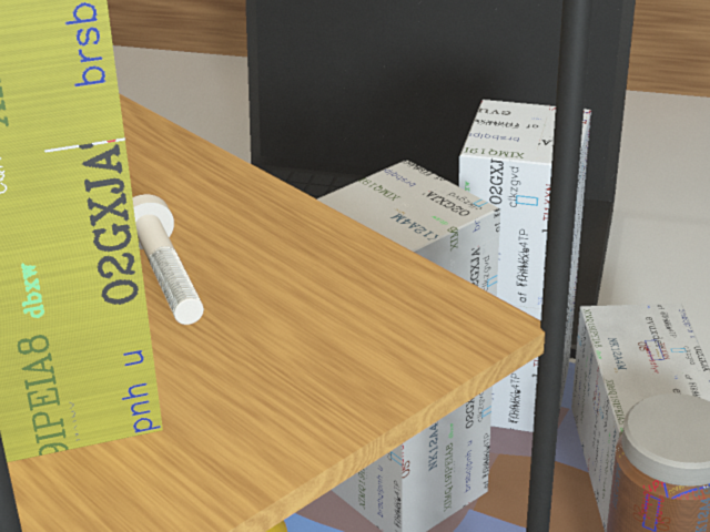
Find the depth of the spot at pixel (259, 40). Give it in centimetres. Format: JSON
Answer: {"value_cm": 106.9}
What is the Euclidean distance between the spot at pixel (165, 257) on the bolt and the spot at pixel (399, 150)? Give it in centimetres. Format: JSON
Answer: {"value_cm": 57.4}
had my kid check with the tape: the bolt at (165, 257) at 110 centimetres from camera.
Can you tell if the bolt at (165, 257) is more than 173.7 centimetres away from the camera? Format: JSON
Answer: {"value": false}
